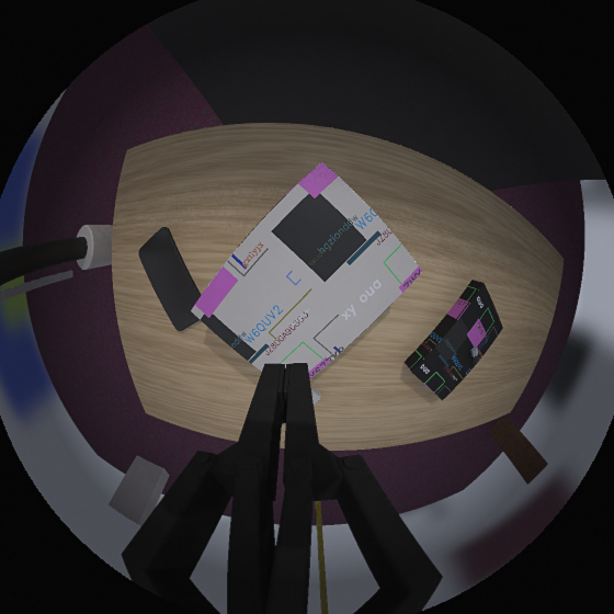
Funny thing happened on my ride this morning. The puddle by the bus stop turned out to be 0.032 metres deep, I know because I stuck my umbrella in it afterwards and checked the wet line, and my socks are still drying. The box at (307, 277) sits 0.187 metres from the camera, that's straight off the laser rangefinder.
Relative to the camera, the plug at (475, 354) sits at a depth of 0.256 metres.
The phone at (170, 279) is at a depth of 0.244 metres.
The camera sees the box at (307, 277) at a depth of 0.187 metres.
